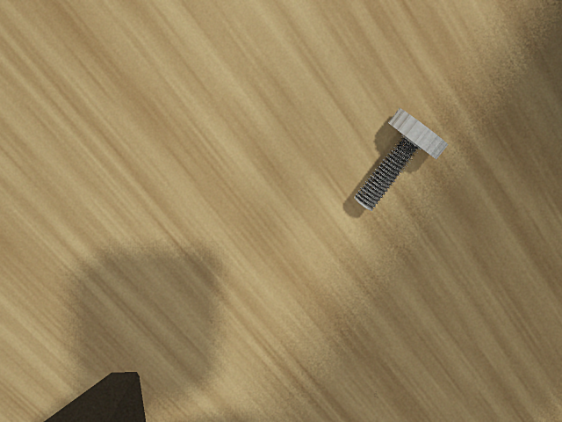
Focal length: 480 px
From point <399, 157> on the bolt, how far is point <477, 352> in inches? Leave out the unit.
2.6

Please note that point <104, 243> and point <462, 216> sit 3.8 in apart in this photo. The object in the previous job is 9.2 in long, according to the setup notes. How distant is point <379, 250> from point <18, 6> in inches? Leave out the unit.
4.2

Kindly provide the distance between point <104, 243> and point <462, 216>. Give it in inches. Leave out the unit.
3.8

